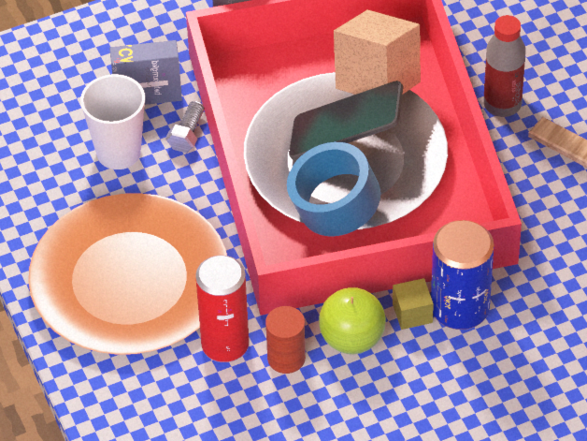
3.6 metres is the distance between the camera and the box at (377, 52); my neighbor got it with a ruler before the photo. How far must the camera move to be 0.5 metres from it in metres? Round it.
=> That comes to 3.1 metres.
